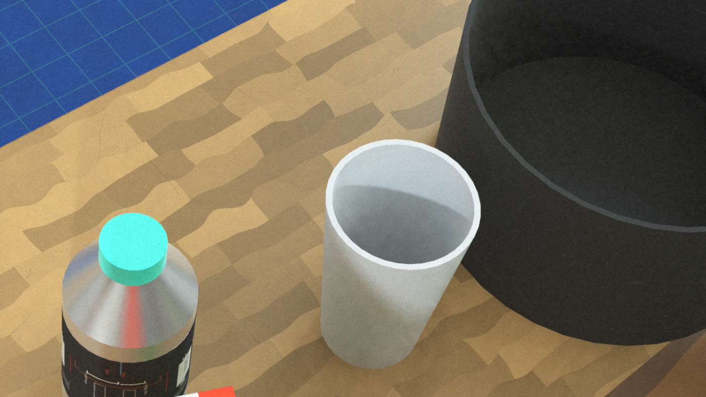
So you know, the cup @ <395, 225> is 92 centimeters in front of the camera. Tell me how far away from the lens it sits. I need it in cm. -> The camera is 92 centimeters from the cup @ <395, 225>.
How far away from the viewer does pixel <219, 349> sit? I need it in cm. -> 93 centimeters from the camera.
